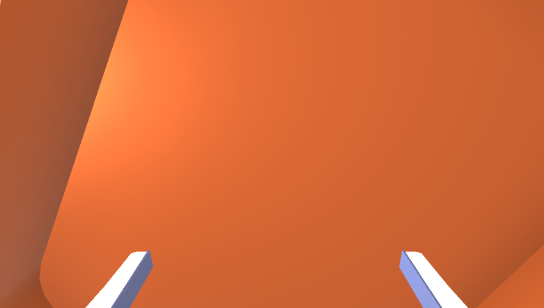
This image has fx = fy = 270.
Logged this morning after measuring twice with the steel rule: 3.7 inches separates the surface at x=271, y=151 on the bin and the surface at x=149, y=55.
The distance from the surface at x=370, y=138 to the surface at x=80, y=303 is 10.4 inches.
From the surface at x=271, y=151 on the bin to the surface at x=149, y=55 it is 3.7 inches.
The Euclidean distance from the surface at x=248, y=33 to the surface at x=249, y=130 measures 2.3 inches.
